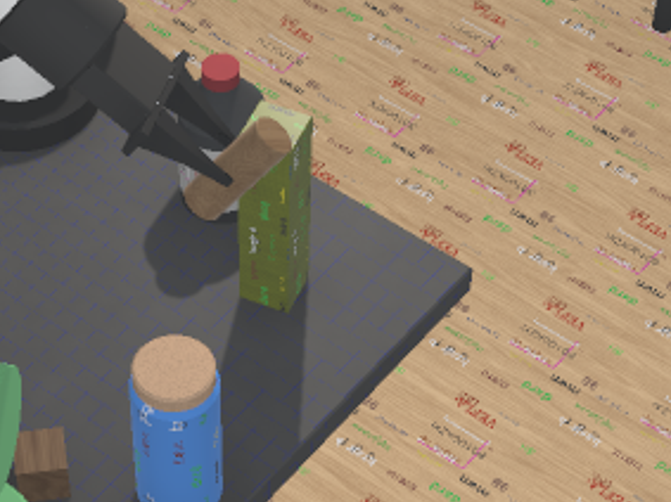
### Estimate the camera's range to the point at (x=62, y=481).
5.3 ft

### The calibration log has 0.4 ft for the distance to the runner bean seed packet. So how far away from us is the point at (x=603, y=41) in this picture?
9.8 ft

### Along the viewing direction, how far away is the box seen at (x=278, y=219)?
5.5 ft

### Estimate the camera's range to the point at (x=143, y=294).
5.8 ft

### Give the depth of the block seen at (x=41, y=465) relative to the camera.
5.3 ft

